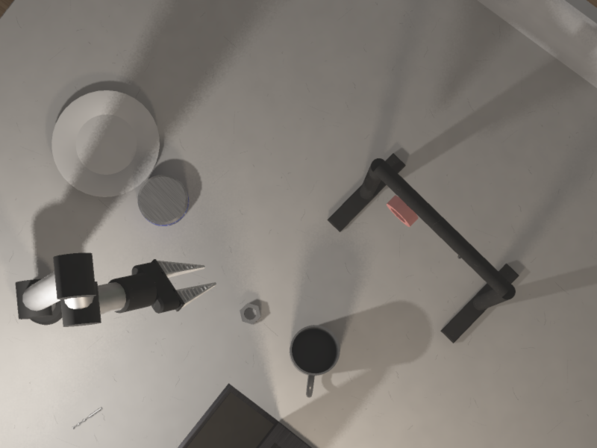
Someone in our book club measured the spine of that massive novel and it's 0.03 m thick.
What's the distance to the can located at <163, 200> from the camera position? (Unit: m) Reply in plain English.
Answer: The can located at <163, 200> has a depth from the camera of 2.75 m.
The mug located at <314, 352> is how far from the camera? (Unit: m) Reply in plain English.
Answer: Along the camera's viewing axis, the mug located at <314, 352> is 2.76 m out.
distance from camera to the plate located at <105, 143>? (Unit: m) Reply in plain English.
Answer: The camera is separated from the plate located at <105, 143> by 2.79 m.
